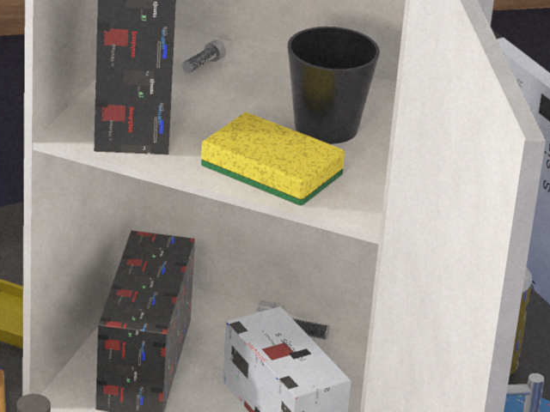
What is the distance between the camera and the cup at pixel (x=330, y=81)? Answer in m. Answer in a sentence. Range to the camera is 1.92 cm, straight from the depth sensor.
About 1.92 meters, going by the photo. Is 1.92 cm a typo?
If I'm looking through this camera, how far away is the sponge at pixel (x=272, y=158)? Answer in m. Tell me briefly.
Maybe 1.89 meters.
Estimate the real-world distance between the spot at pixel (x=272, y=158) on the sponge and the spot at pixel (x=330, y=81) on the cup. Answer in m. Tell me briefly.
0.09 meters or so.
